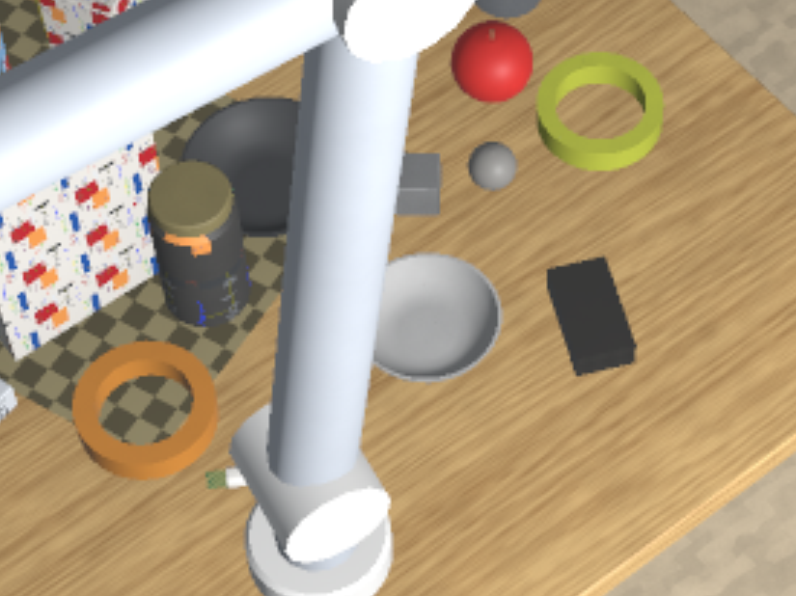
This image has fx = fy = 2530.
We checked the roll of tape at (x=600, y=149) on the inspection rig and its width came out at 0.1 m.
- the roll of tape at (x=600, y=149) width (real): 0.1 m
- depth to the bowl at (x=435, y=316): 1.96 m
